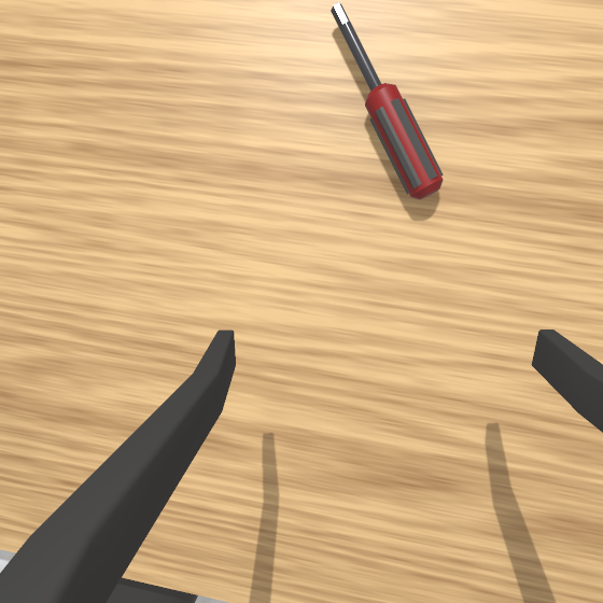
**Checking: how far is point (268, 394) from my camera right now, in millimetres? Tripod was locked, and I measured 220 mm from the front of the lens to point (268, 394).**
220

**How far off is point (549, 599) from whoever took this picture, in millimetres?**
210

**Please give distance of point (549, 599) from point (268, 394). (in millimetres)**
166

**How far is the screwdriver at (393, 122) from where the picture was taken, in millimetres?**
191

